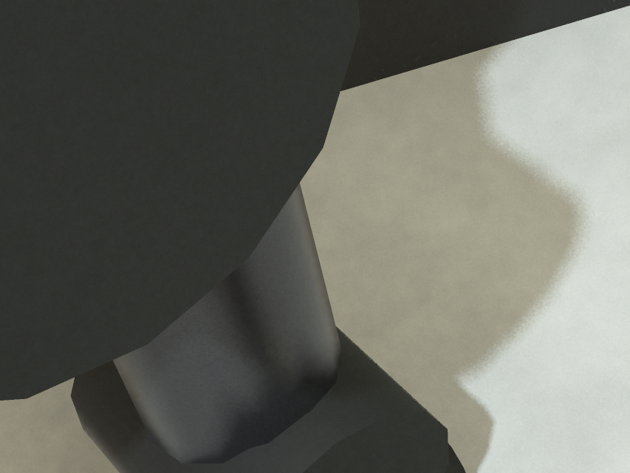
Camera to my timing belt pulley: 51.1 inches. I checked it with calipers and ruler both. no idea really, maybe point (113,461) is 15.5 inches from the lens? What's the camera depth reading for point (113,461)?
18.2 inches
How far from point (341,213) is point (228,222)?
18 inches
